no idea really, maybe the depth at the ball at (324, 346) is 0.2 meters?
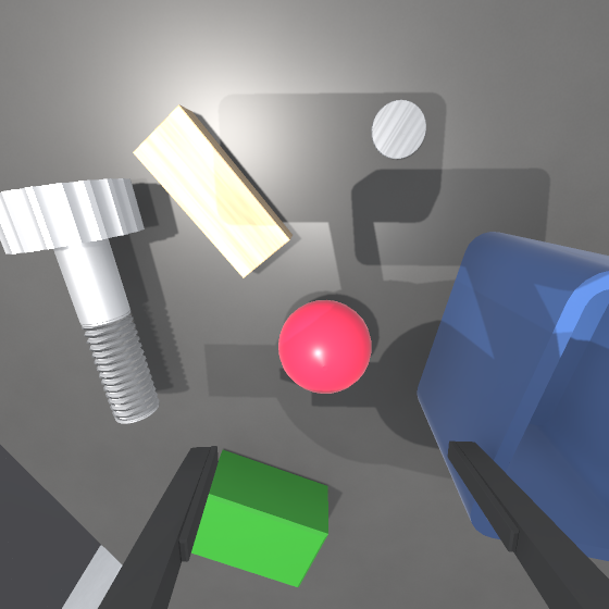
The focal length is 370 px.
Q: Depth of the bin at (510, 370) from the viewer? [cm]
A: 11.2
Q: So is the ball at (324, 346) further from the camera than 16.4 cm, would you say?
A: No.
